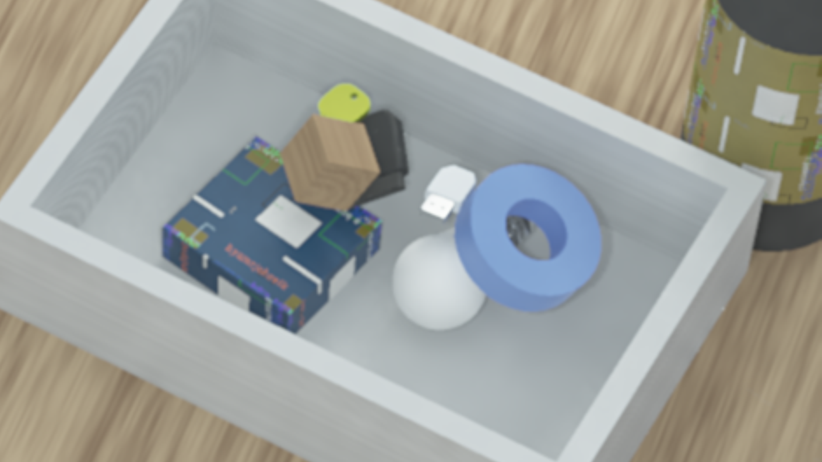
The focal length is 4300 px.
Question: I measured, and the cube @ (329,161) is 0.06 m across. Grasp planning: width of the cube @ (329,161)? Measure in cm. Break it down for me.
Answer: True size = 6.0 cm (as stated)
There's nothing to calculate: the width is 6.0 cm.
